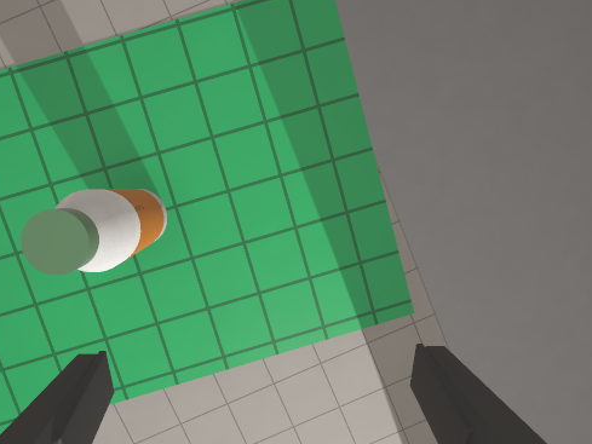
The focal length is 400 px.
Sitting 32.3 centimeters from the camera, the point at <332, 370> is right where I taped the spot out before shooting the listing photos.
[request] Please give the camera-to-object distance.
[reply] 32.3 centimeters
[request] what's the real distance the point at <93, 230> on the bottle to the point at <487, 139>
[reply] 100.8 centimeters
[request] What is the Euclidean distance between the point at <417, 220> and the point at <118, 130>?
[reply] 82.5 centimeters
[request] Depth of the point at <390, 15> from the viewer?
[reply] 94.1 centimeters
